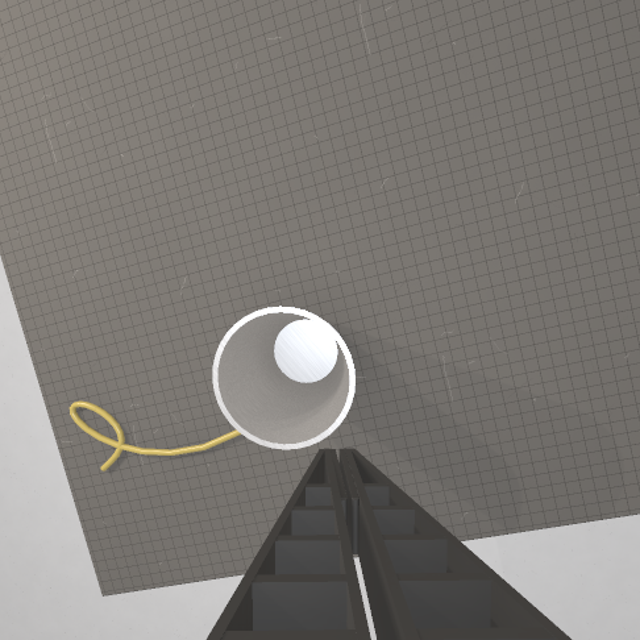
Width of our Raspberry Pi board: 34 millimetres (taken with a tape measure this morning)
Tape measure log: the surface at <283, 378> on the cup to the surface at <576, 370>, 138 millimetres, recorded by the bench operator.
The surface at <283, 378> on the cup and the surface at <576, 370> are 138 millimetres apart.
